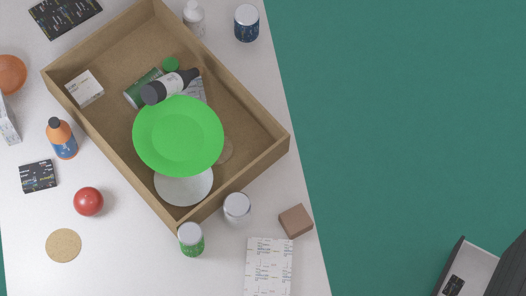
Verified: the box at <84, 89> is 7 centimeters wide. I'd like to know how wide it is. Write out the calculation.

True size ≈ 7.0 cm, as given
There's nothing to calculate: the width is 7.0 cm.
